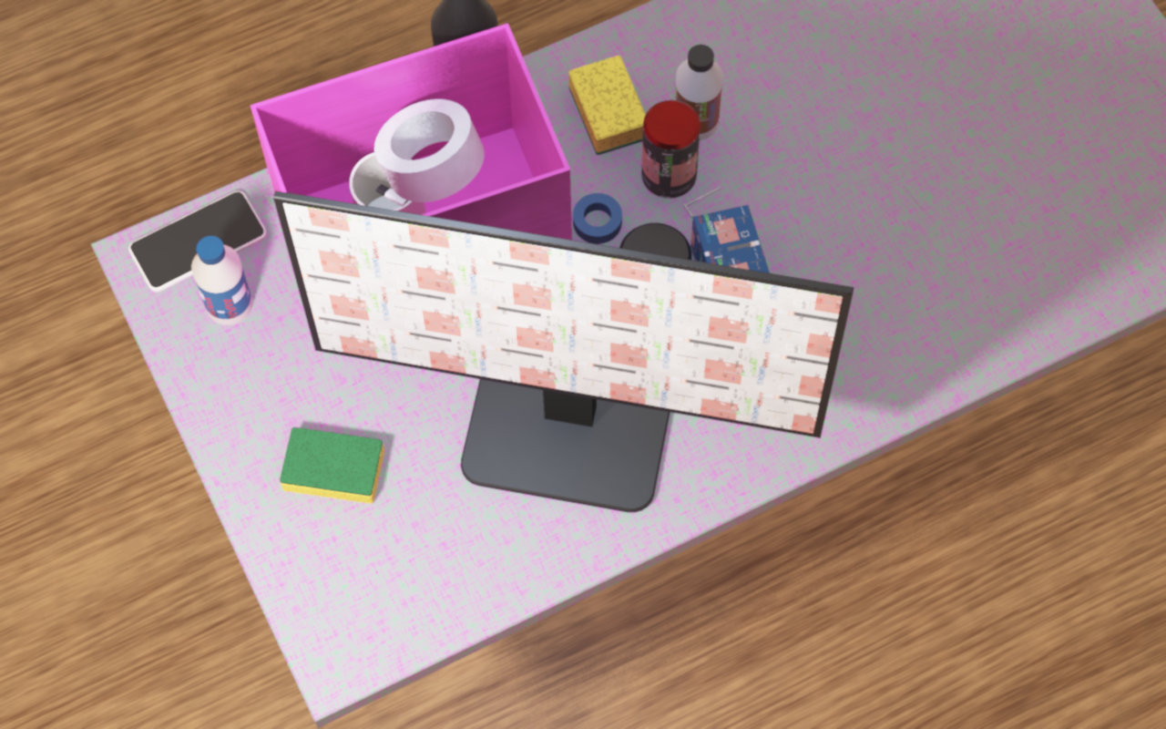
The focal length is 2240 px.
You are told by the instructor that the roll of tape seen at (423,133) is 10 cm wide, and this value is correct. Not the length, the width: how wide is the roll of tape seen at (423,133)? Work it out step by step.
True span = 10.0 cm (from the question)
Answer: 10.0 cm
